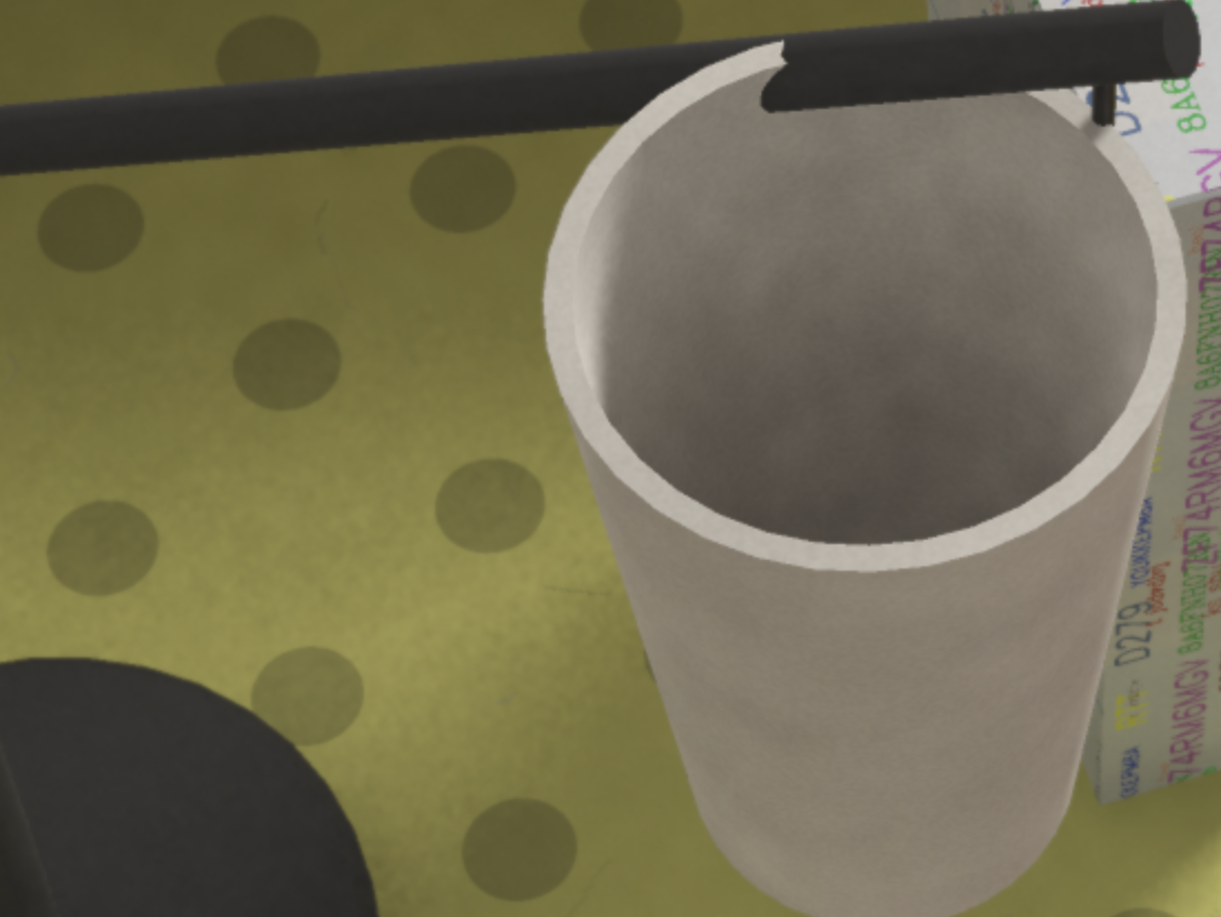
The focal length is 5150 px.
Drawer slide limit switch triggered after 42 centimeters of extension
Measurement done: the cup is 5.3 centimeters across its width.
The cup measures 5.3 centimeters across.
